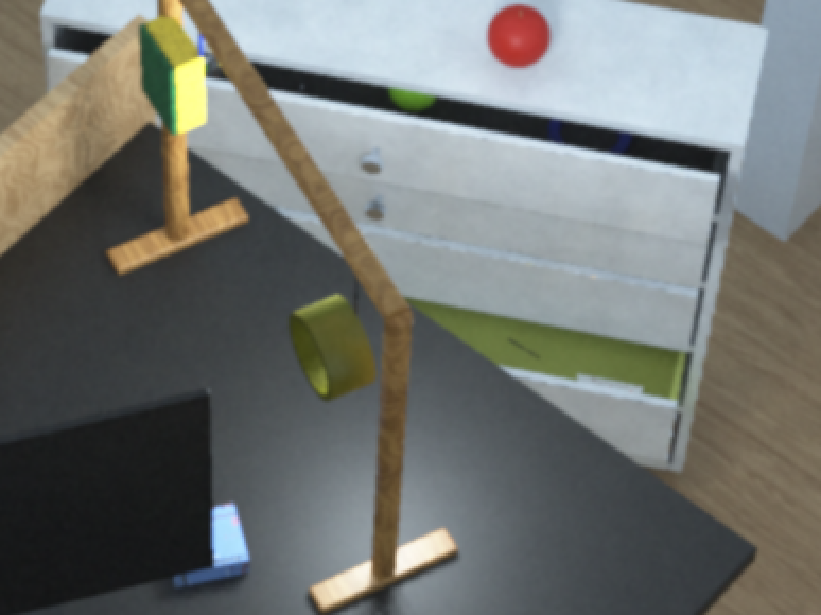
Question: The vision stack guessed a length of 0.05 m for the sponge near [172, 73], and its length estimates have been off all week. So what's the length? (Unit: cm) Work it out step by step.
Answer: Distance ≈ 349.5 cm
Edge pixels: (169, 17), (175, 133)
Size in pixels = √((175 − 169)² + (133 − 17)²) = 116 px
Focal length ≈ 3450 px
Physical size = distance × size in pixels ÷ focal length = 349.5 × 116 ÷ 3450 = 11.8 cm
